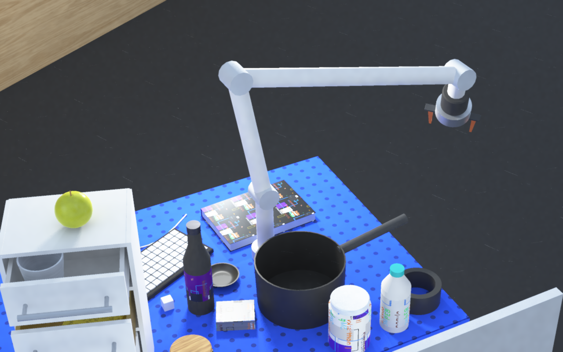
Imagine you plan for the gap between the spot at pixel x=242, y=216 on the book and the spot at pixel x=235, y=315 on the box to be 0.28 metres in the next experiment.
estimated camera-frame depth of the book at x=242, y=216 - 2.39 metres.
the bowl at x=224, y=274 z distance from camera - 2.25 metres.
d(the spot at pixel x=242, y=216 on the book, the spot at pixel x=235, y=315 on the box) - 0.35 metres.
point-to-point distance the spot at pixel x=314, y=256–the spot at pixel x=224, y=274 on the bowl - 0.21 metres.
